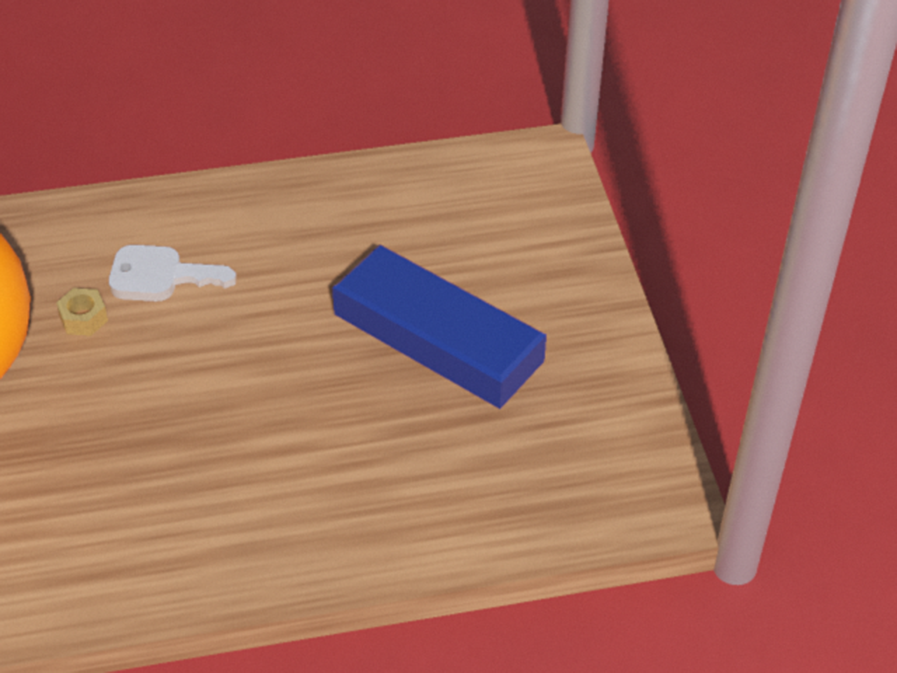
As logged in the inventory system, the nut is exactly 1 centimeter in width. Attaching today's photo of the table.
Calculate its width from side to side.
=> 1 centimeter
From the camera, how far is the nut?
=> 38.7 centimeters
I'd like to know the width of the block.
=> 1.9 centimeters
